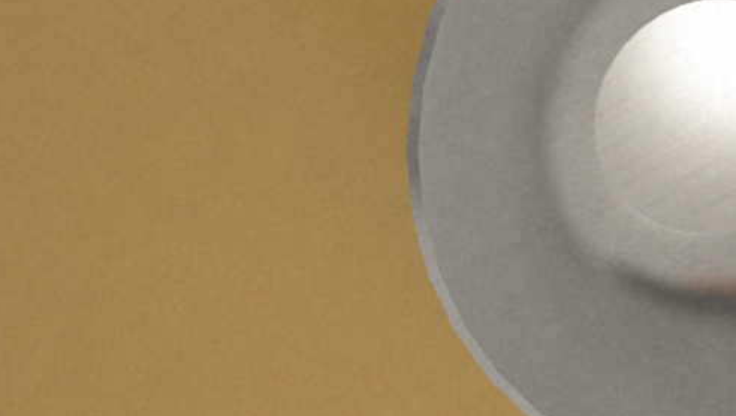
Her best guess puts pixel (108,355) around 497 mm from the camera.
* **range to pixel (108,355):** 327 mm
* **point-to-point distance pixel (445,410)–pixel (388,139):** 104 mm
